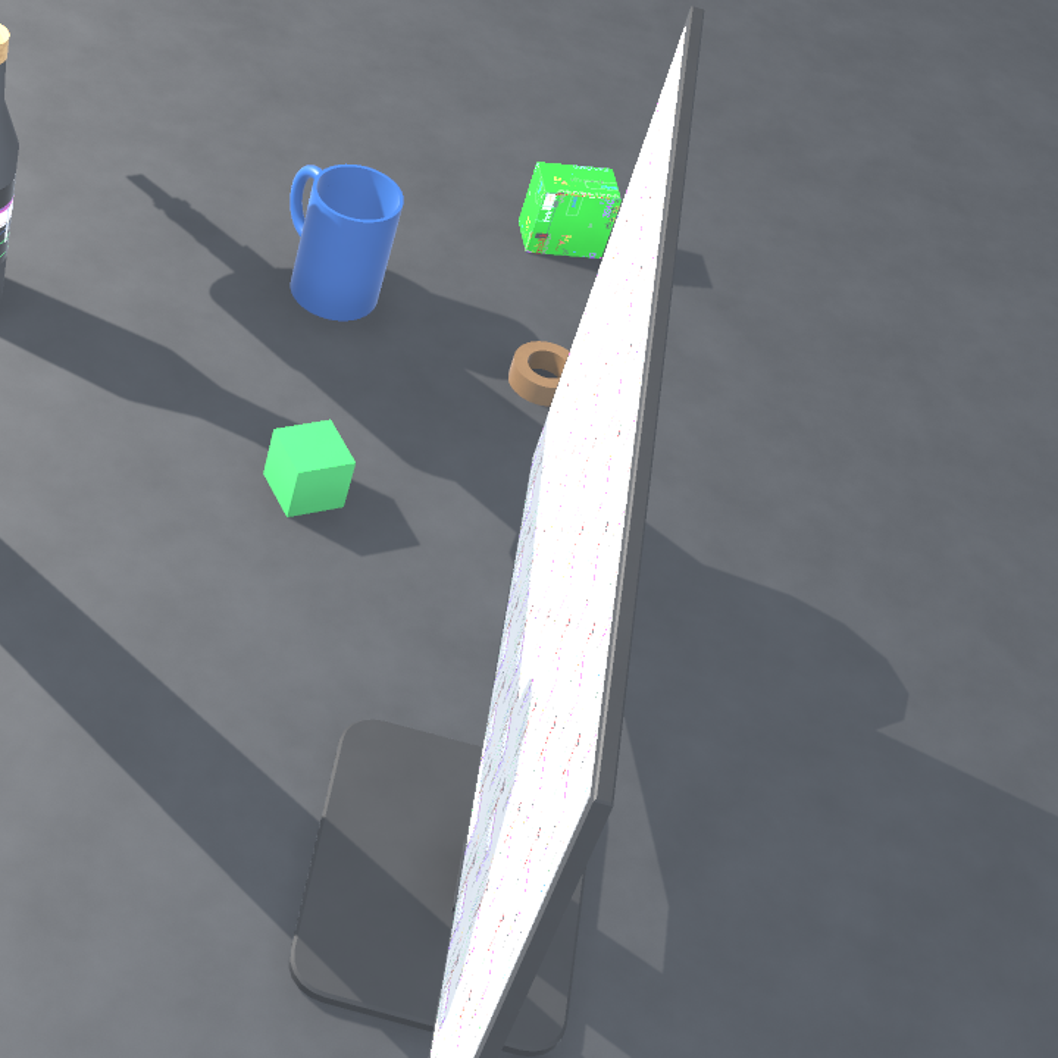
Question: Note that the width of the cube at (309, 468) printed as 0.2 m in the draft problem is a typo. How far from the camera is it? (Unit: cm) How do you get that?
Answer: Real size ≈ 6.6 cm
Opposite edges: (265, 475), (353, 460)
Apparent size = √((353 - 265)² + (475 - 460)²) = 89 px
Focal length ≈ 2280 px
Distance = focal length × real size / apparent size = 2280 × 6.6 / 89 = 169.1 cm
